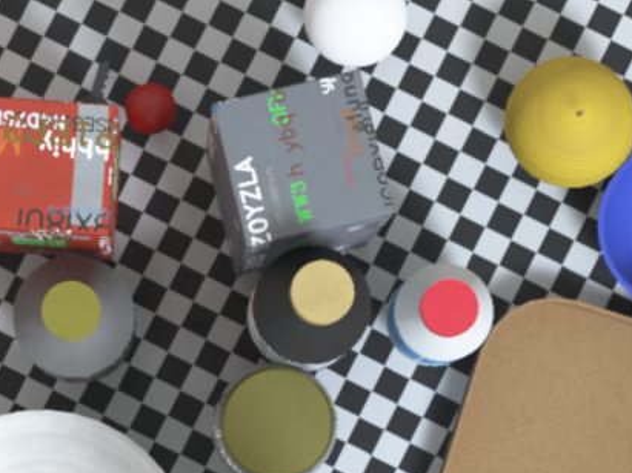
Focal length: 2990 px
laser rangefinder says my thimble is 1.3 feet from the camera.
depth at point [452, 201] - 5.5 feet
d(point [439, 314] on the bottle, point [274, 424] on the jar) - 0.3 feet
